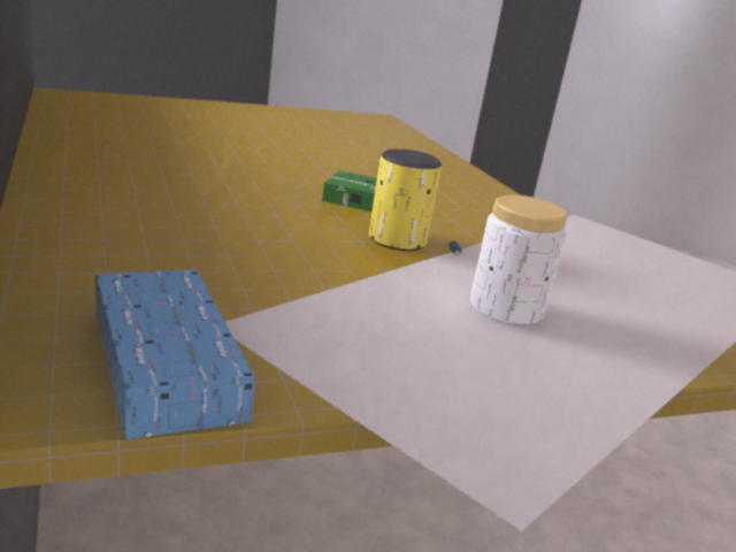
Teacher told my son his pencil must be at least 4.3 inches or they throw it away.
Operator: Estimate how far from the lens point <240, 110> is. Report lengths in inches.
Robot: 58.5
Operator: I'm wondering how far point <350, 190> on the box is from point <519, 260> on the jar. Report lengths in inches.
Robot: 14.2
